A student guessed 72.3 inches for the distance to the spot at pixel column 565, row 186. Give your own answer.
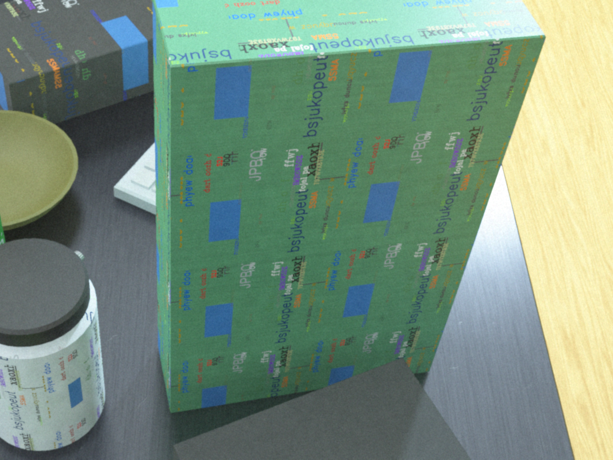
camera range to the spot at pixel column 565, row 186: 80.4 inches
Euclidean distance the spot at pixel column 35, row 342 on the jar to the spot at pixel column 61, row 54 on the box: 12.9 inches
